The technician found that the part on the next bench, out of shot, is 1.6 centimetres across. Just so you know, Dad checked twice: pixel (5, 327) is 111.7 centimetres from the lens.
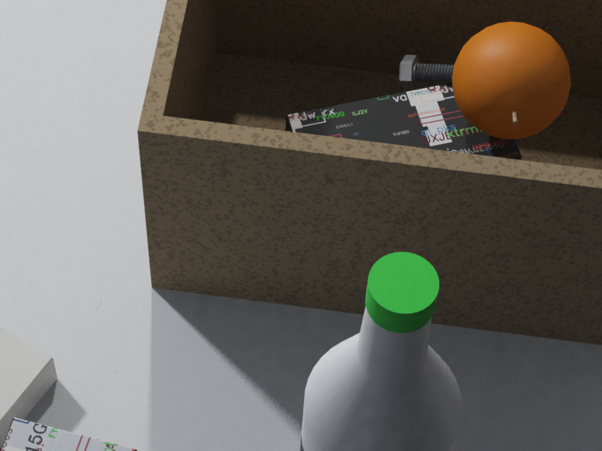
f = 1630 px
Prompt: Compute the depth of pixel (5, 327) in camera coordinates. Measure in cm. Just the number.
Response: 111.7

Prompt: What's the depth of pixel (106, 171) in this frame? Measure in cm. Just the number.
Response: 118.8

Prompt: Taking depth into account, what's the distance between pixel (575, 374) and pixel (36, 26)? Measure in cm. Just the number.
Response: 48.9

